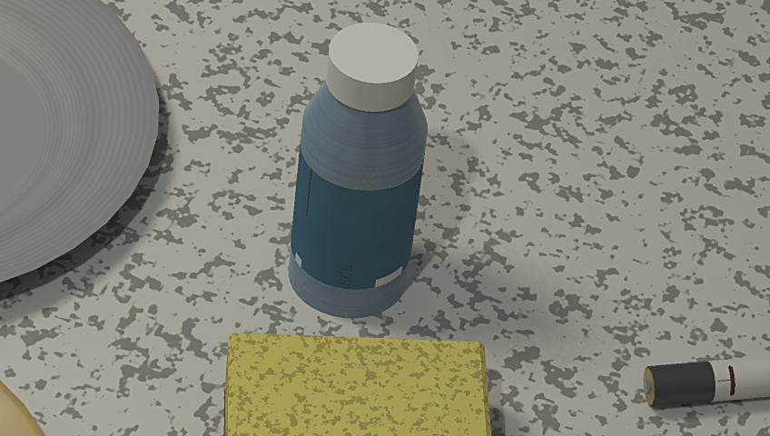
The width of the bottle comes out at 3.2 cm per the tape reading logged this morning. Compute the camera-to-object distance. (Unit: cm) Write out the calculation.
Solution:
Real size = 3.2 cm (your figure)
Edges: (297, 163), (421, 176)
Apparent size = sqrt((421 - 297)^2 + (176 - 163)^2) = 125 px
Focal length: about 2970 px
Distance = focal length * real size / apparent size = 2970 * 3.2 / 125 = 76.0 cm
